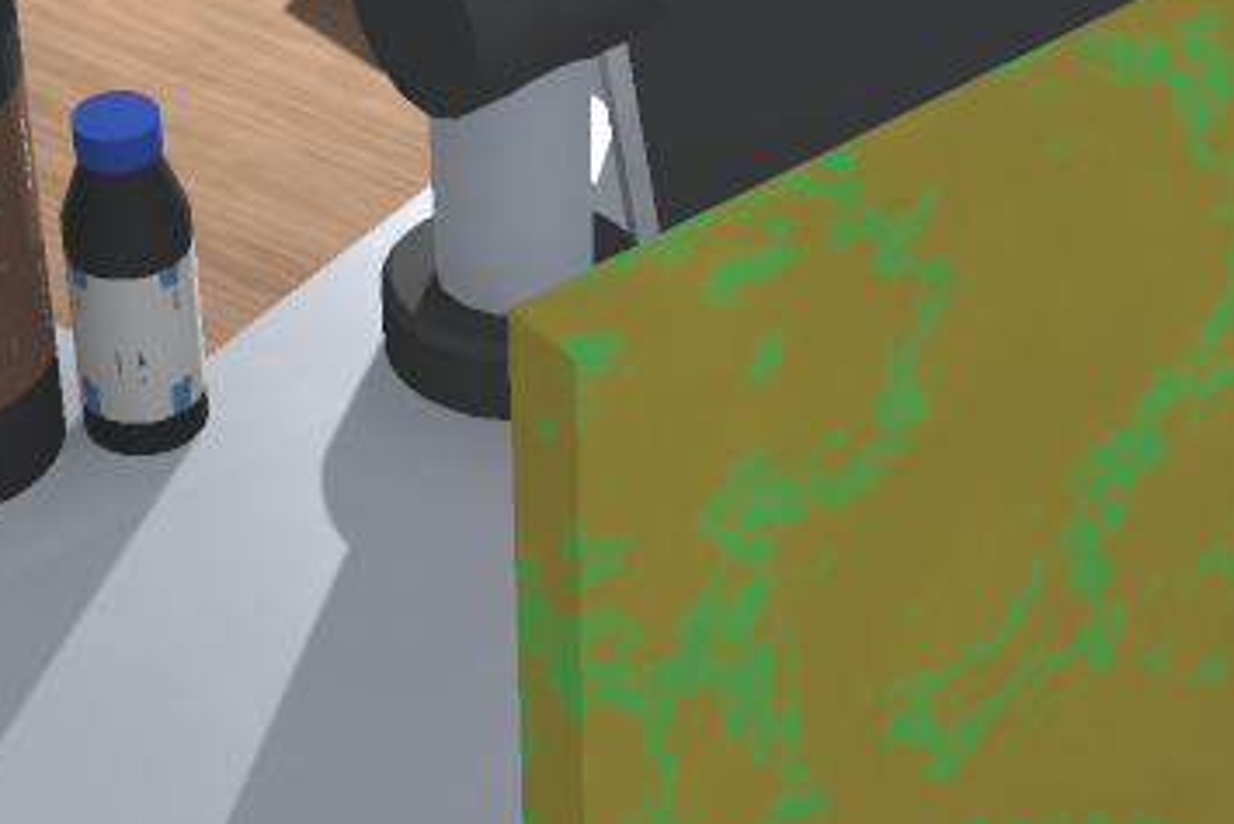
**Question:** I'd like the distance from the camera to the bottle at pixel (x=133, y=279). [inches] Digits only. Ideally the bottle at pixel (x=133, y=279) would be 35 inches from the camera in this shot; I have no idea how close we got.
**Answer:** 47.2

